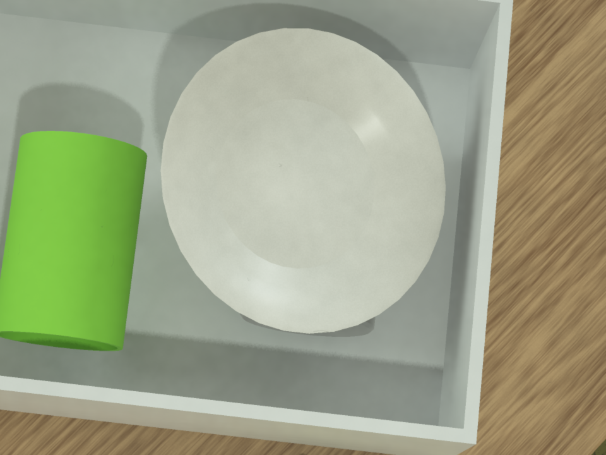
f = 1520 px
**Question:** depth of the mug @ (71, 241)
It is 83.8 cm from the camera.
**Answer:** 83.8 cm

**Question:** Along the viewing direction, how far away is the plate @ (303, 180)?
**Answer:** About 86 cm

